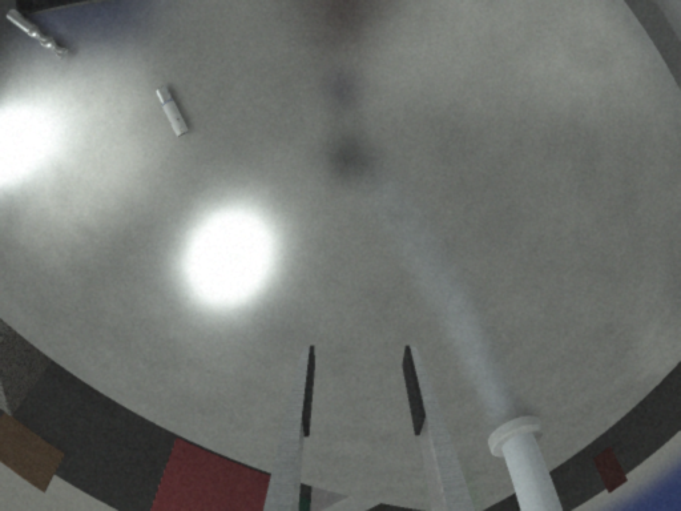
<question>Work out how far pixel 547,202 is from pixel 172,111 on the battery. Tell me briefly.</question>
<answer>approx 334 millimetres</answer>
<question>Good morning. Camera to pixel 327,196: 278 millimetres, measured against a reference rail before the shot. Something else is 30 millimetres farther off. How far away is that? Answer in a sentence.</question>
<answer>That would be 308 millimetres.</answer>
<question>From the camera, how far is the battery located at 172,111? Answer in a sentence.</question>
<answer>It's 234 millimetres away.</answer>
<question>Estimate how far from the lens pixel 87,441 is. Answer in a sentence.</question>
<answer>That's 1748 millimetres.</answer>
